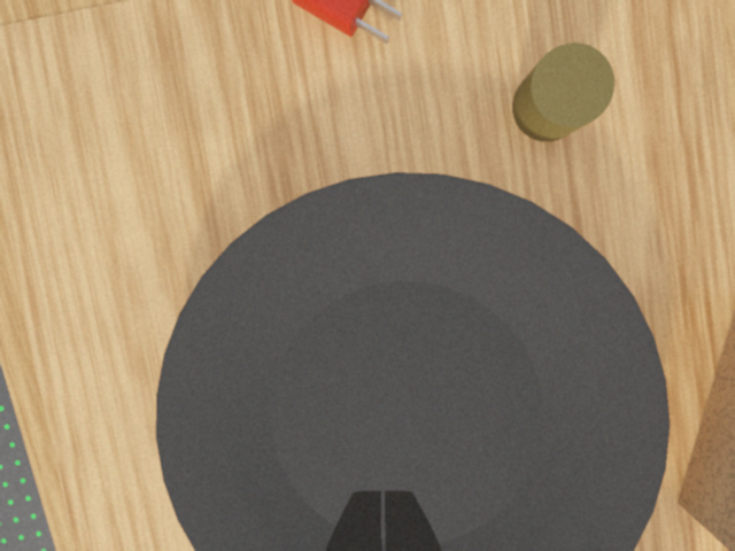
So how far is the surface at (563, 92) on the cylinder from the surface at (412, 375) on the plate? 6.1in
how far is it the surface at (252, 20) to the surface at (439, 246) 6in
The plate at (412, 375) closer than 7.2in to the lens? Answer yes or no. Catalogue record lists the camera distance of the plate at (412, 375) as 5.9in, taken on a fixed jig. yes
